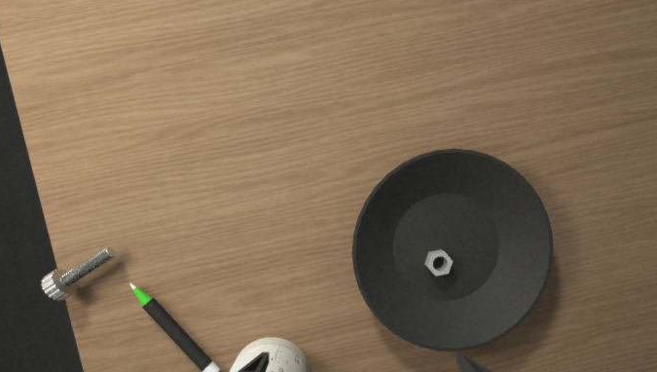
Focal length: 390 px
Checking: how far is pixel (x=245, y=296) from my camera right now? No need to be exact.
13 inches
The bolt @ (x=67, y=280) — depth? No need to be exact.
12 inches
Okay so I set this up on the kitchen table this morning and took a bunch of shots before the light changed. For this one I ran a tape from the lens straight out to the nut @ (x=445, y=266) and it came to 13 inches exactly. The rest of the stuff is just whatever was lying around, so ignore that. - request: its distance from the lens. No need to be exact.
13 inches
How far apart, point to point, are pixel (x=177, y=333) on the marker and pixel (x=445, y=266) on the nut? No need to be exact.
9 inches
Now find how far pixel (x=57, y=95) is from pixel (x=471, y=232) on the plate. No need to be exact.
15 inches
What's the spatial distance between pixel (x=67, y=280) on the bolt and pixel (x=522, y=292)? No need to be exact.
15 inches
